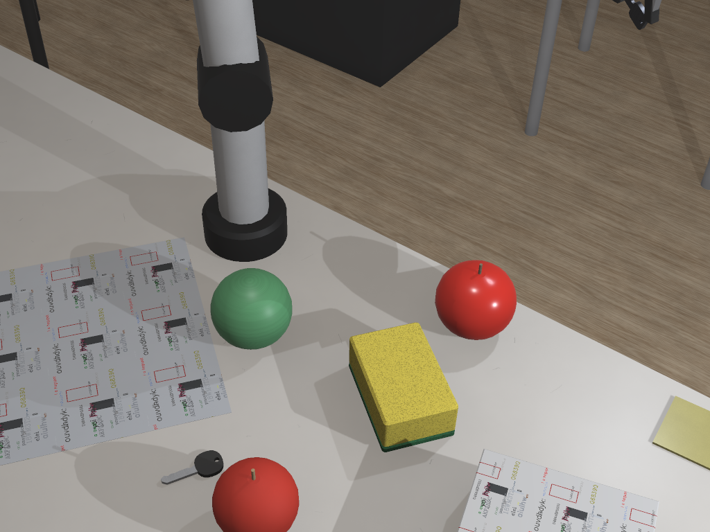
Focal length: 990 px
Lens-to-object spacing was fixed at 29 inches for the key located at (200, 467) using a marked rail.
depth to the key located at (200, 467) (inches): 29
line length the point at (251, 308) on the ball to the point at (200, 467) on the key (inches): 5.1
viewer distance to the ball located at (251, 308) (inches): 30.7
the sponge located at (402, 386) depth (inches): 29.6
